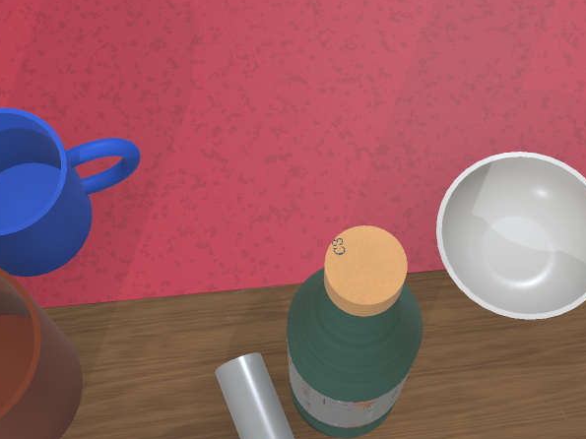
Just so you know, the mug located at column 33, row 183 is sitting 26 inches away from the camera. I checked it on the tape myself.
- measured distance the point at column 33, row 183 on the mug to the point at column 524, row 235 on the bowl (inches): 11
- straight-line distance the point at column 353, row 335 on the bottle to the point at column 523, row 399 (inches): 8
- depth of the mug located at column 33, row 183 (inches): 26
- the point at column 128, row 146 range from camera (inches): 24
